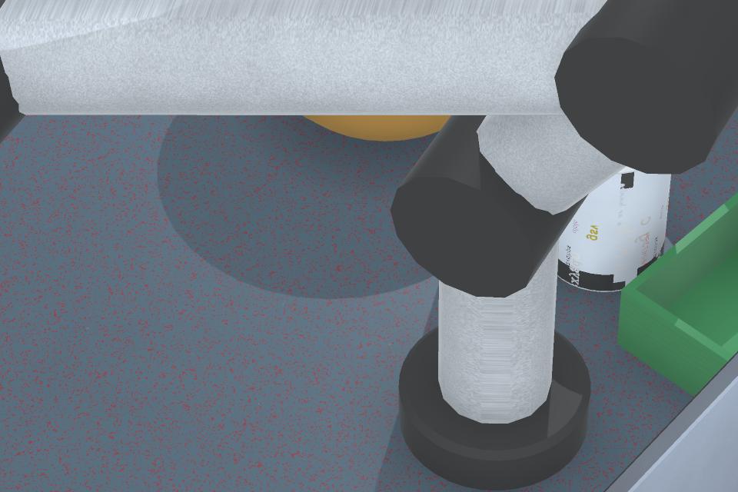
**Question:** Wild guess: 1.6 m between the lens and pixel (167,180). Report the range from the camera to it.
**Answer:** 1.74 m

